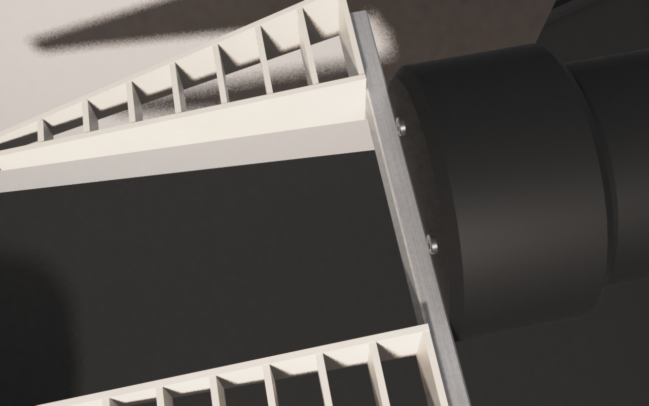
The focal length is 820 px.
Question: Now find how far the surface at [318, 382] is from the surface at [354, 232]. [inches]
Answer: approx 3.1 in

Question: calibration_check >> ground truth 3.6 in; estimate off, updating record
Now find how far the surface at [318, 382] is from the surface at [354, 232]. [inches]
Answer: Straight line: 3.6 in.

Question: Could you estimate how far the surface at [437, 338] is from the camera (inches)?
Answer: The depth is 8.9 in.

